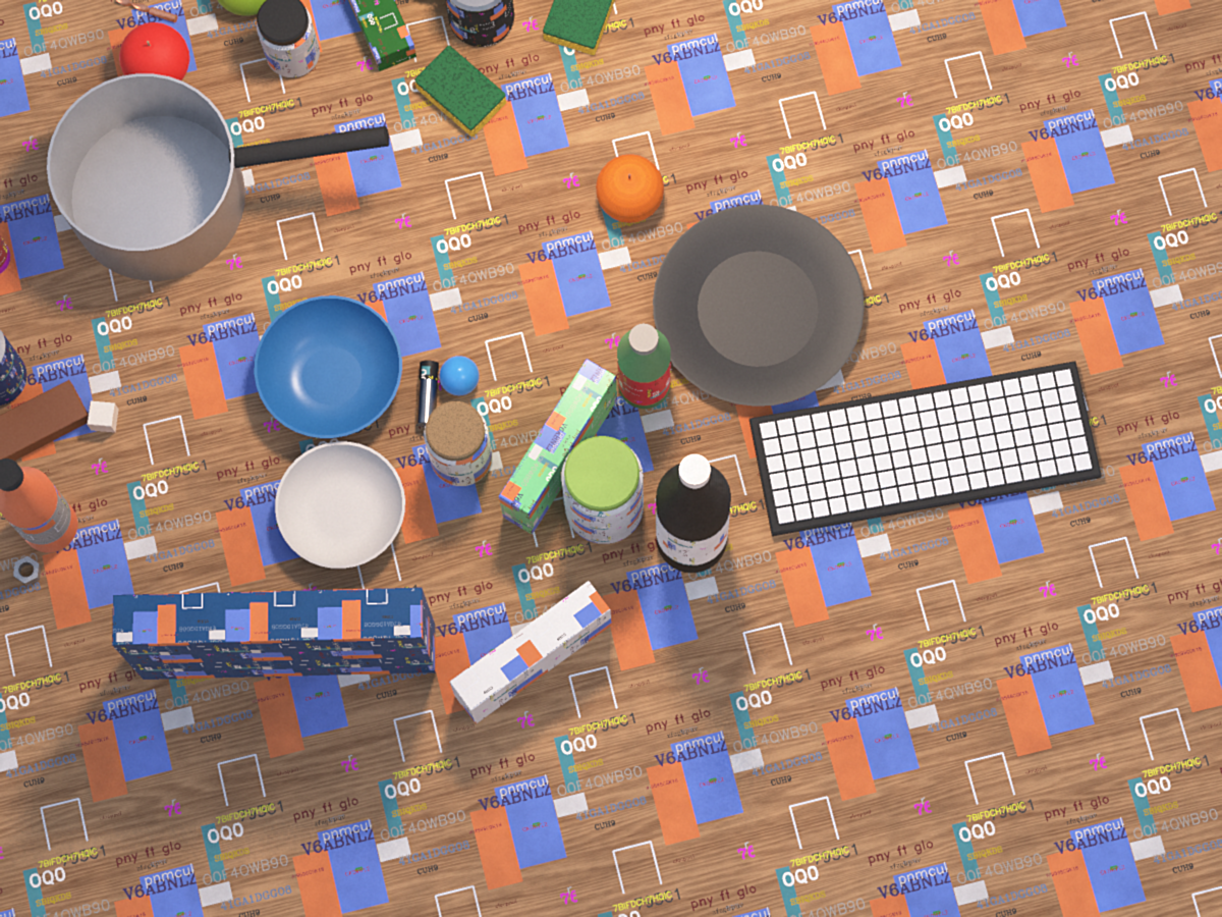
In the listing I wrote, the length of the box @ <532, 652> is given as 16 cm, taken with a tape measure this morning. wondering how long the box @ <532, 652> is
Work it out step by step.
Physical size ≈ 16.0 cm (from the question)
Answer: 16.0 cm
